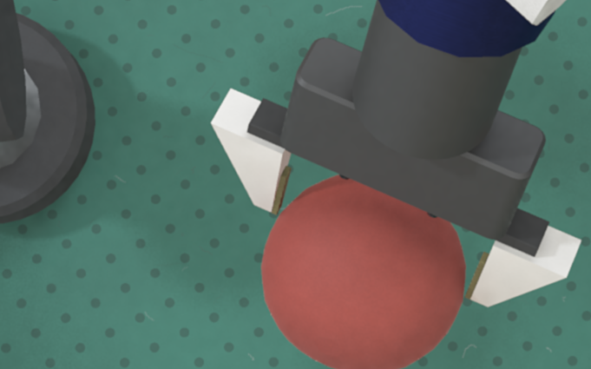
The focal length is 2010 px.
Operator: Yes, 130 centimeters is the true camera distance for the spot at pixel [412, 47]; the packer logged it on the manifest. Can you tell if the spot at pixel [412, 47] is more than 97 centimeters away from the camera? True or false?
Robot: True.
